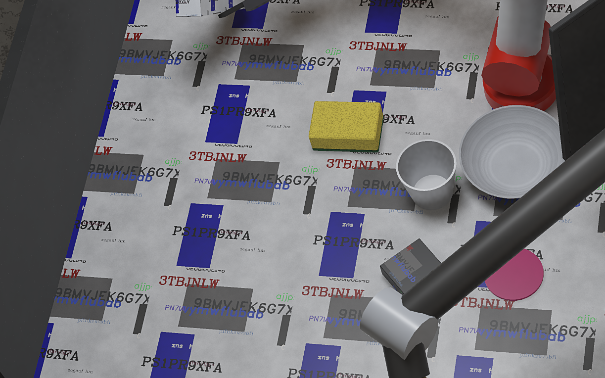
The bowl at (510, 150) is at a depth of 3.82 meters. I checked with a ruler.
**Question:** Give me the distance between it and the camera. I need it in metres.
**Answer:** 3.82 meters.

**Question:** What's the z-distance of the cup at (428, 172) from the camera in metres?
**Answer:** 3.82 meters.

